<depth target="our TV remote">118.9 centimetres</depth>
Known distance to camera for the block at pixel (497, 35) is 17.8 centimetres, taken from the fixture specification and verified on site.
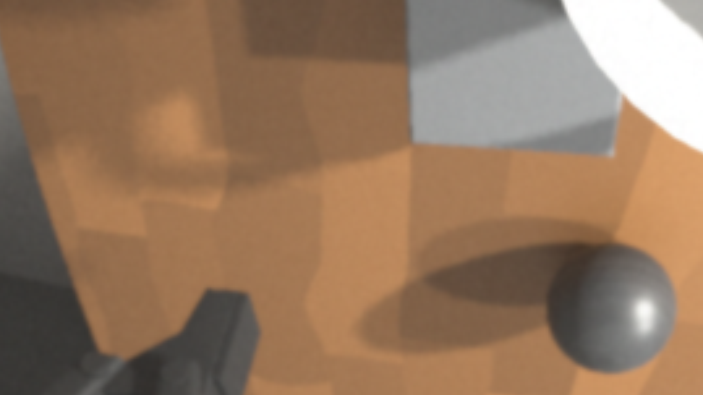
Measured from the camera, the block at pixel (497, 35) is 17.8 centimetres away.
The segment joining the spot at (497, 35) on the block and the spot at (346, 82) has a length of 7.2 centimetres.
